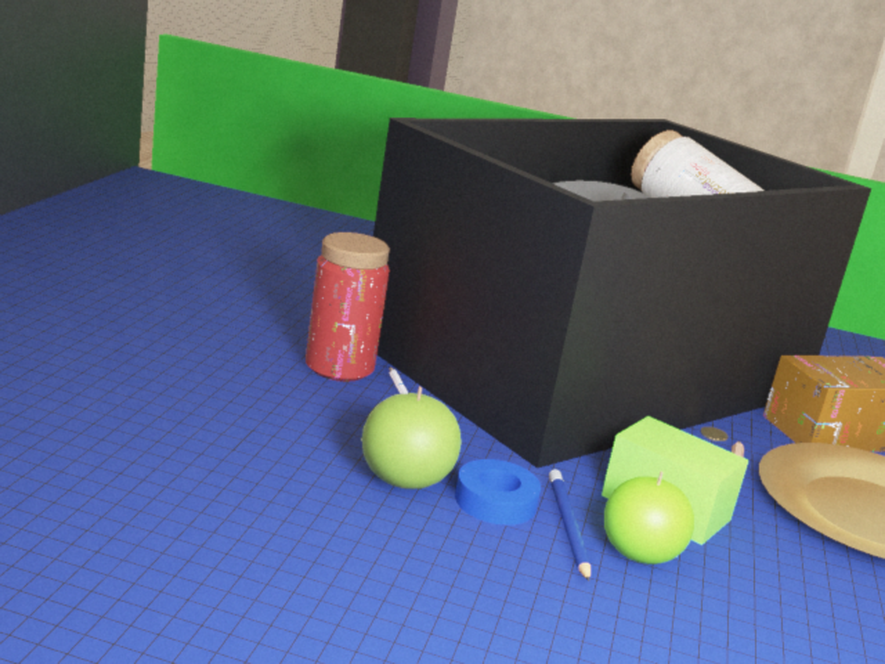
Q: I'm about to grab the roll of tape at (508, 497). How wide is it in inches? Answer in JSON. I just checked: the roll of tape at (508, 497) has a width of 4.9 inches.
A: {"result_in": 4.9}
